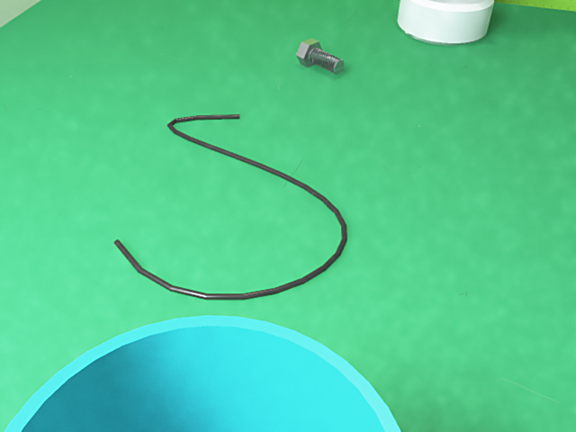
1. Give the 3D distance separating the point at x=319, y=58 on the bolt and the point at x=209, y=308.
about 25.4 cm
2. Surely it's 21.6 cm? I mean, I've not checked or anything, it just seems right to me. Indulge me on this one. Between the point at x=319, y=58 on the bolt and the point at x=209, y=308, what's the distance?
about 25.4 cm
